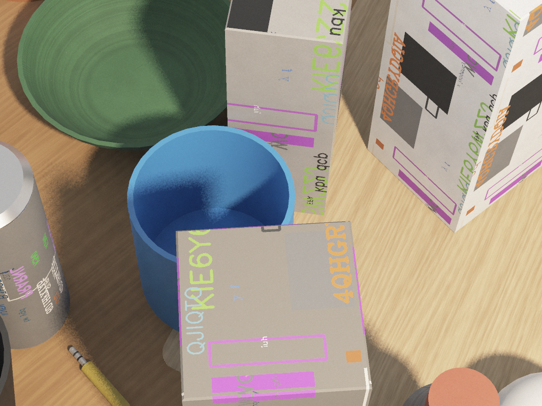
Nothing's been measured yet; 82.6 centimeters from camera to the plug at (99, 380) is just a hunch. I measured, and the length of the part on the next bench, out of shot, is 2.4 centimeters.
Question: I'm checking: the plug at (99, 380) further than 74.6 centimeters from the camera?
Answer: no

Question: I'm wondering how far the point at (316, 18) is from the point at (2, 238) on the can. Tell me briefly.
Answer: Straight-line distance, the point at (2, 238) on the can to the point at (316, 18): 17.8 centimeters.

